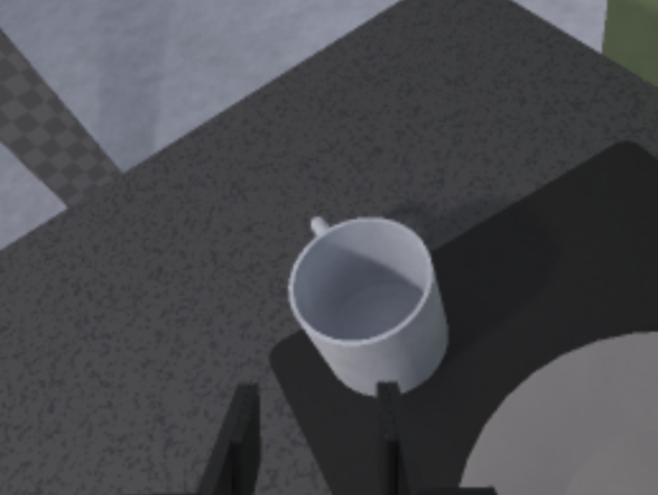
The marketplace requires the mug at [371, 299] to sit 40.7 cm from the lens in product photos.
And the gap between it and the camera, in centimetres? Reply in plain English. The scene depth at the mug at [371, 299] is 46.3 cm.
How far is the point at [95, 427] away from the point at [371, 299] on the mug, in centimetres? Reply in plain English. As the crow flies, the point at [371, 299] on the mug to the point at [95, 427] is 23 cm.
